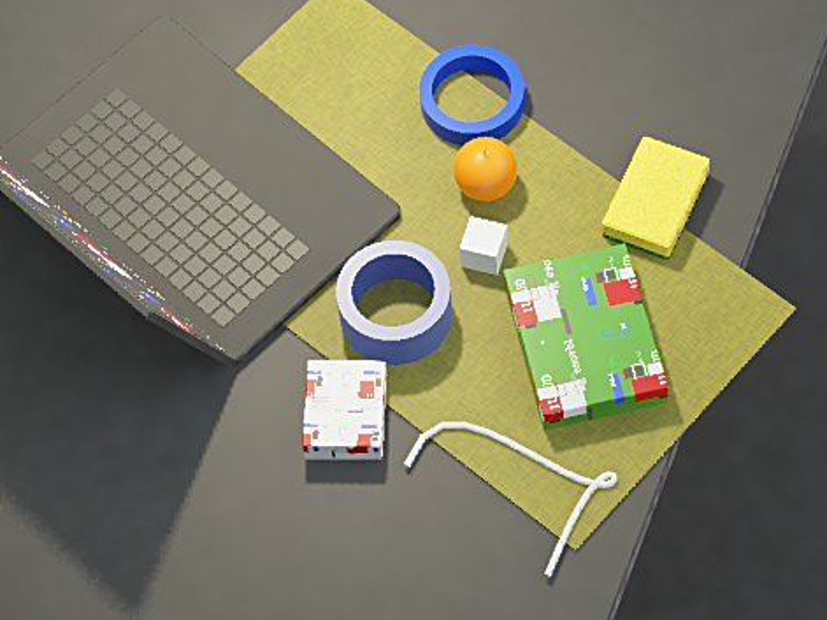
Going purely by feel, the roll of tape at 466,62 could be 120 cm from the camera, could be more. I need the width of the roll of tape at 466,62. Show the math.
Distance ≈ 275.5 cm
Edge pixels: (420, 95), (524, 95)
Size in the image = 524 - 420 = 104 px
Focal length ≈ 2900 px
Real size = distance * size in the image / focal length = 275.5 * 104 / 2900 = 9.9 cm
